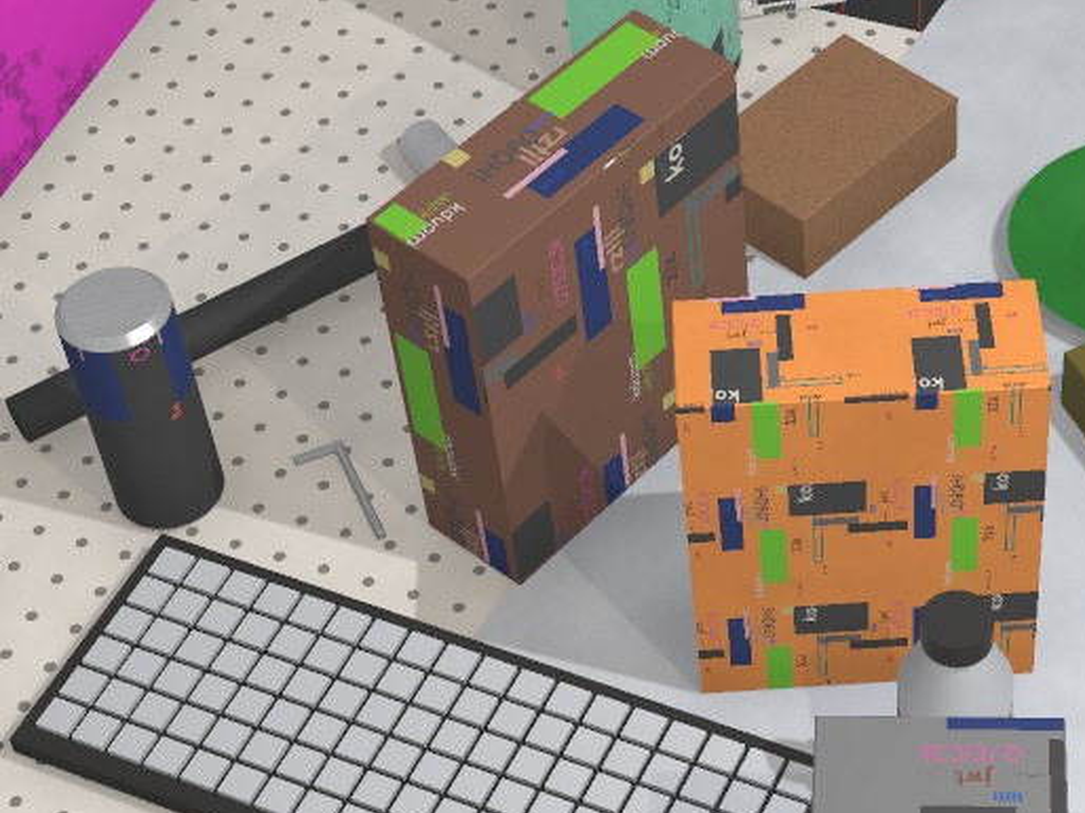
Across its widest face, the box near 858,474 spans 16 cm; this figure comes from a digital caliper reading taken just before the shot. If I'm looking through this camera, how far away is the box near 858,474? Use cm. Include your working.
Real size ≈ 16.0 cm, as given
Edges: (685, 497), (1045, 475)
Size in the image = √((1045 − 685)² + (497 − 475)²) = 361 px
Focal length ≈ 2740 px
Depth = focal length × real size ÷ size in the image = 2740 × 16.0 ÷ 361 = 121.4 cm
